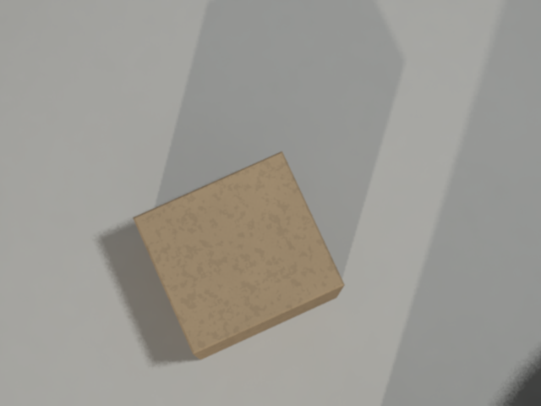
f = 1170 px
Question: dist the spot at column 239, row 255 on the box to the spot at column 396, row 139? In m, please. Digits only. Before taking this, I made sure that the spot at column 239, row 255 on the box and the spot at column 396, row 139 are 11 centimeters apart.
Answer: 0.11

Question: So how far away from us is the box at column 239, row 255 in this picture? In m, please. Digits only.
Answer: 0.474

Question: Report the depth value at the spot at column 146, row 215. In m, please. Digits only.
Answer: 0.477

